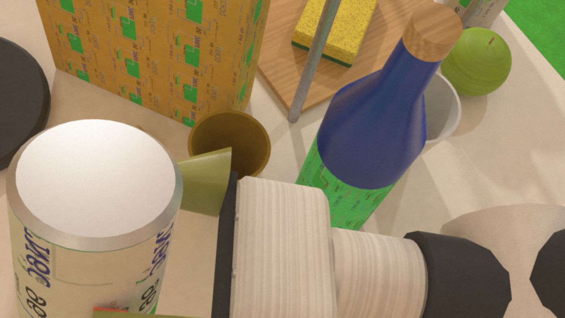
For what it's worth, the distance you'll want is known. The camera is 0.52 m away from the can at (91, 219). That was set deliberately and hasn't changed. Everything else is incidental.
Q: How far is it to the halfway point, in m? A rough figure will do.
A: 0.26 m.
